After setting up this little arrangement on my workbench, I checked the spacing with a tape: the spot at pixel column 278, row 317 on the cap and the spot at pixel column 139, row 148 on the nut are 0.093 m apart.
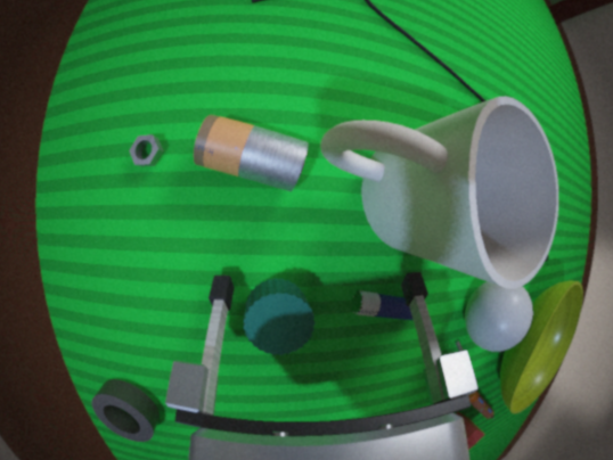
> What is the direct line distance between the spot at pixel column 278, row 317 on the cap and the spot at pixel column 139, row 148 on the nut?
0.093 m
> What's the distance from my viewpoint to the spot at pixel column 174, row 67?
0.089 m
